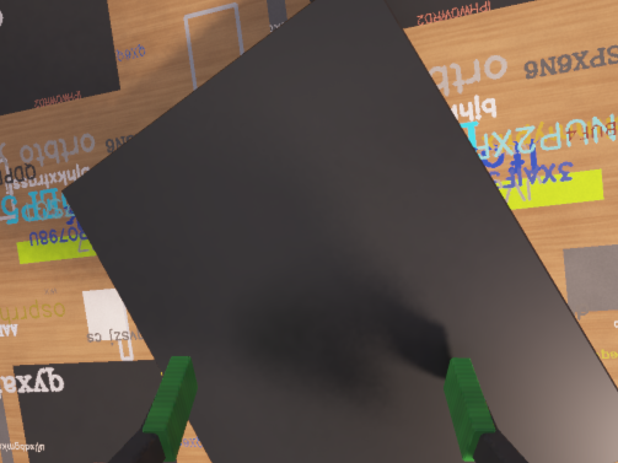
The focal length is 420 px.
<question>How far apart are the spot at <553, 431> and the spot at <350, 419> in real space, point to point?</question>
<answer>Roughly 2.9 inches.</answer>
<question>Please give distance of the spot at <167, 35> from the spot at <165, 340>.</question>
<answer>Straight line: 5.5 inches.</answer>
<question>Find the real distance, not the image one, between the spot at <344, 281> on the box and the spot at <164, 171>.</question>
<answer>~3.4 inches</answer>
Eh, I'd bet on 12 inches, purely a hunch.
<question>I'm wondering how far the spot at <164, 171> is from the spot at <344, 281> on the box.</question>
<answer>Somewhere around 3.4 inches.</answer>
